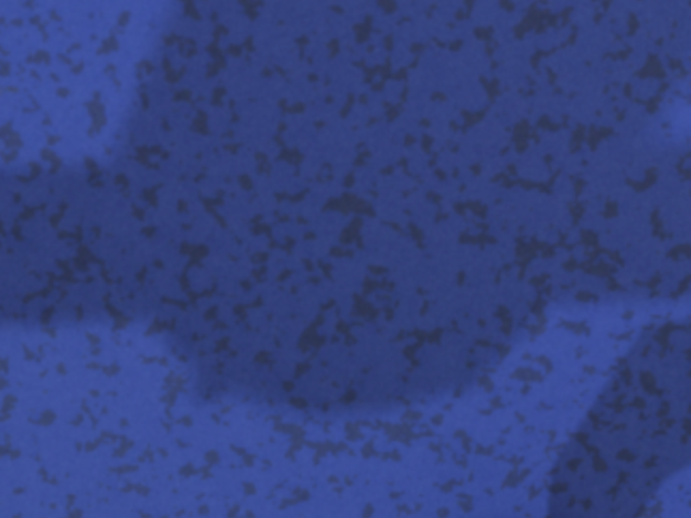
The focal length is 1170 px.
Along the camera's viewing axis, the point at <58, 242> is 15.6 centimetres out.
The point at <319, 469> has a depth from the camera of 17.1 centimetres.
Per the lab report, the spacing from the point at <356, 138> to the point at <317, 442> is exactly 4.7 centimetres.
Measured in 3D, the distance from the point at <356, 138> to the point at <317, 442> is 4.7 centimetres.
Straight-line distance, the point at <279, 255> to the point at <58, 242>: 3.2 centimetres.
